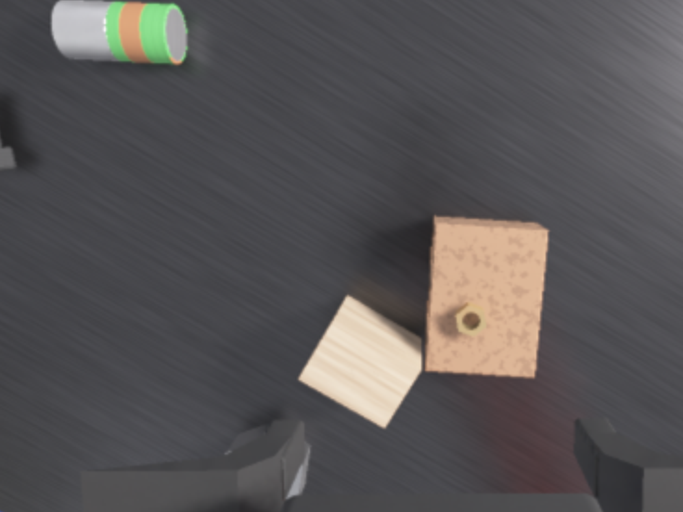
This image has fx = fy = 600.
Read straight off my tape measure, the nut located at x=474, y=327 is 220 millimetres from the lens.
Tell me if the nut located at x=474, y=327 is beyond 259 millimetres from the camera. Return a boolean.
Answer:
false
